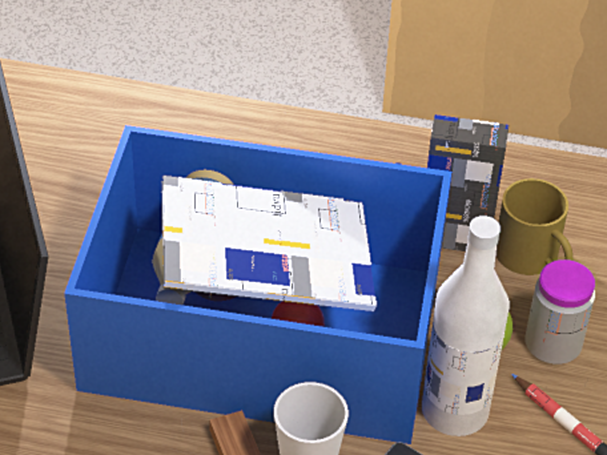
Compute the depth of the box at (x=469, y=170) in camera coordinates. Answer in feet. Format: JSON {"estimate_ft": 6.1}
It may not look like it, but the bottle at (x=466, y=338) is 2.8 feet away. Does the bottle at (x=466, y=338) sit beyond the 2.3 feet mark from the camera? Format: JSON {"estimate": true}
